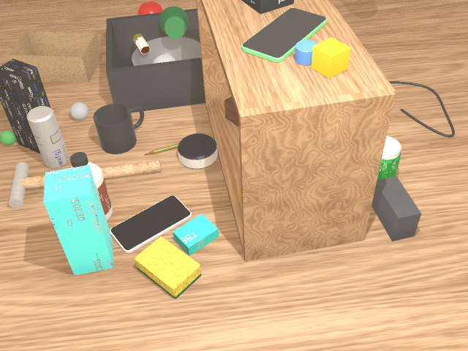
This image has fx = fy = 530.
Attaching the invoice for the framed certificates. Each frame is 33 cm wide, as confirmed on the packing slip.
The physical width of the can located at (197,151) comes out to 8 cm.
